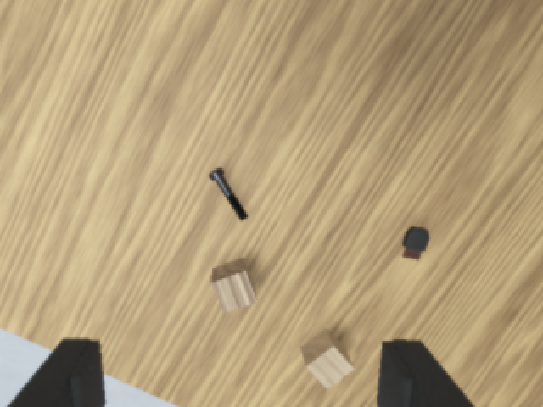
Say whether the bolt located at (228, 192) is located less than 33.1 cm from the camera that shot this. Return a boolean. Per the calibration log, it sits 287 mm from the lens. true
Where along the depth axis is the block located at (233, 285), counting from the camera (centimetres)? 28.8 cm
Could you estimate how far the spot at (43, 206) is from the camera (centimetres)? 28.4 cm
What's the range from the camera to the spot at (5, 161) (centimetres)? 27.5 cm
